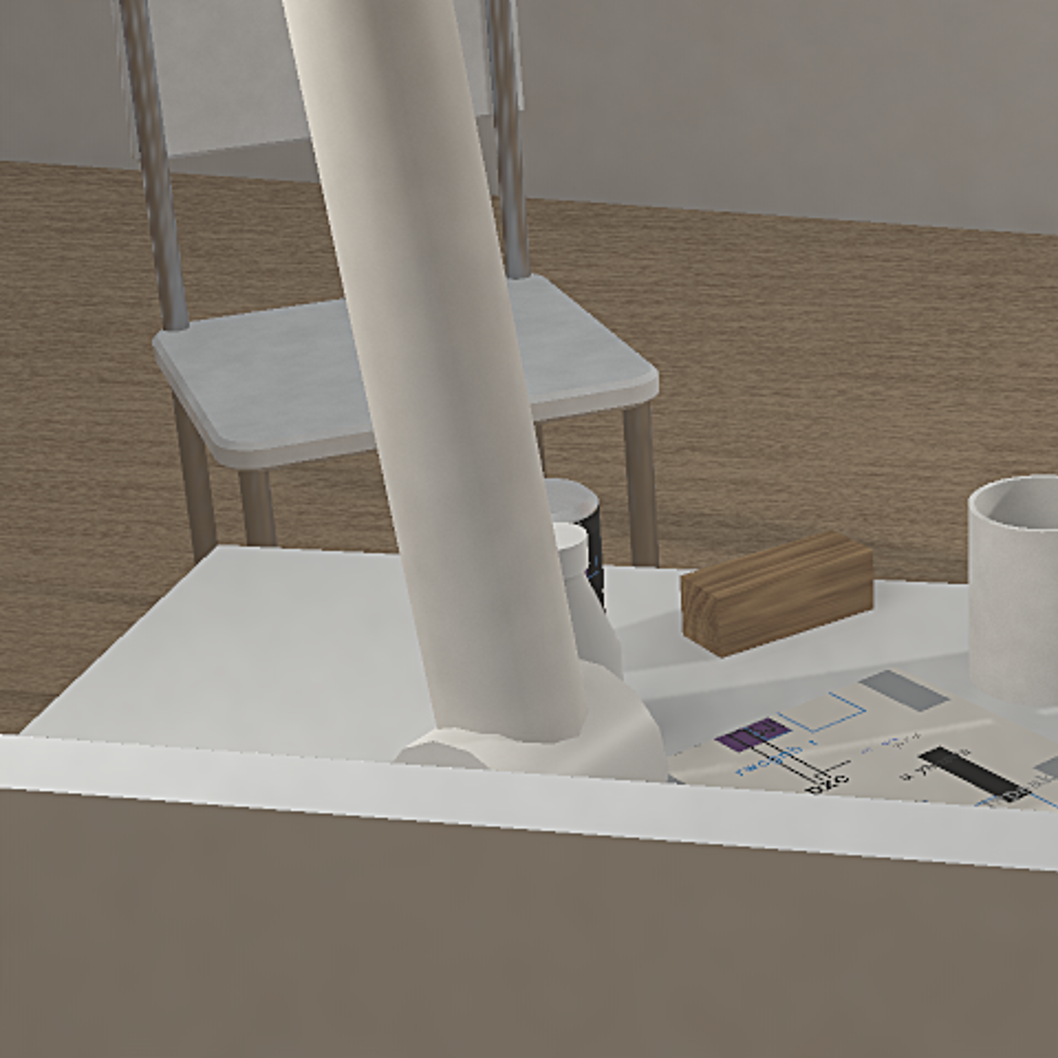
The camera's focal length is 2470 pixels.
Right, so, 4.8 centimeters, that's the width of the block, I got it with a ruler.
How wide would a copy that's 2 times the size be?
It works out to 9.6 centimeters.
